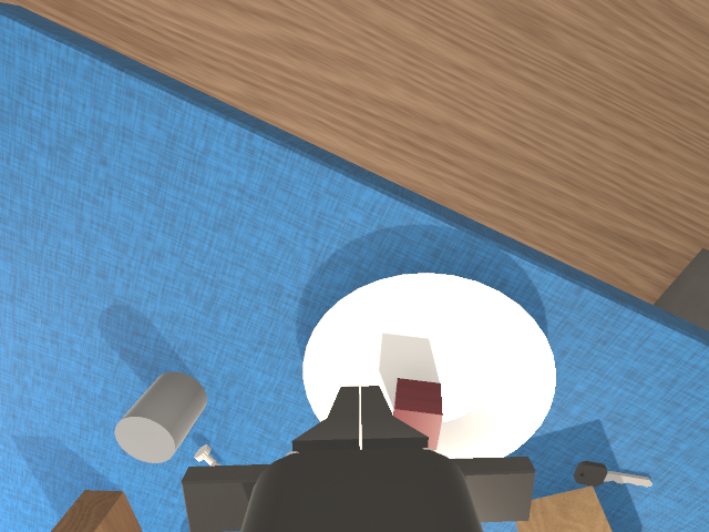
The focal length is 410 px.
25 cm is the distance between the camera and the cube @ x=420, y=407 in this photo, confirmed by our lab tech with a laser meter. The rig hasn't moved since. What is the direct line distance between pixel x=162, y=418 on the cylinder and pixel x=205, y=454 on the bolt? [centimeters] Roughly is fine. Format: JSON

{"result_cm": 7}

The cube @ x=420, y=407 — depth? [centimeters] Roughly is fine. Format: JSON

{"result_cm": 25}

